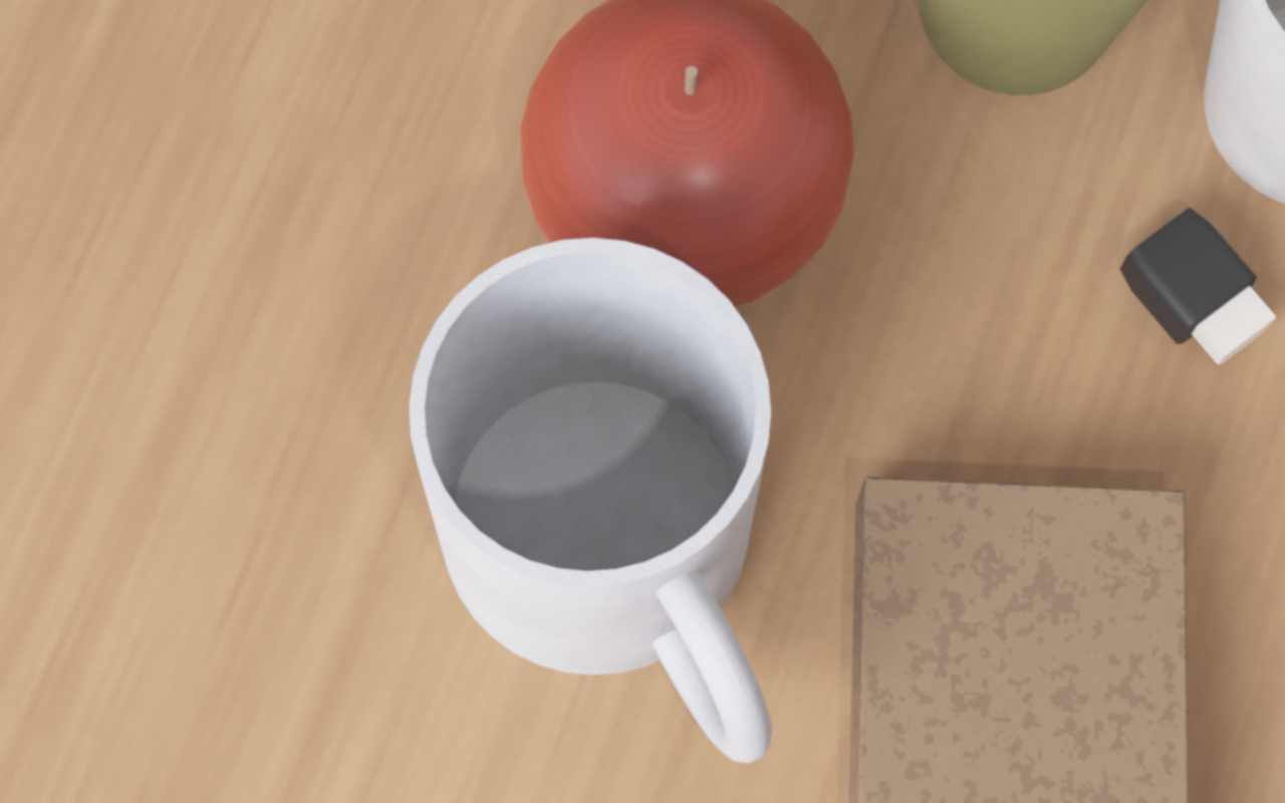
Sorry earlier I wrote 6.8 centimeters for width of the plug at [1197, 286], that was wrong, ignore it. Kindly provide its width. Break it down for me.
Distance: about 64.7 cm
Endpoints: (1152, 235), (1246, 345)
Span in the image = sqrt((1246 - 1152)^2 + (345 - 235)^2) = 145 px
Focal length: about 2720 px
Actual span = distance * span in the image / focal length = 64.7 * 145 / 2720 = 3.4 cm
